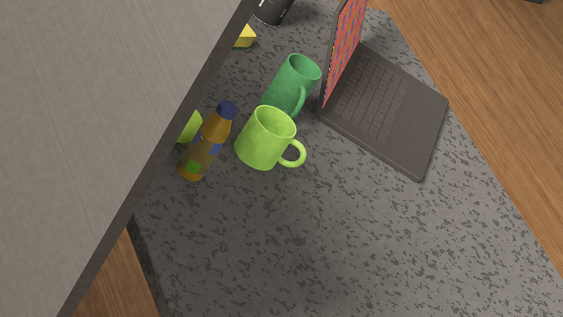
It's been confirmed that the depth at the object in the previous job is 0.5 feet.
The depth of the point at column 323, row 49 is 7.5 feet.
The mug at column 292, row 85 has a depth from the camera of 6.5 feet.
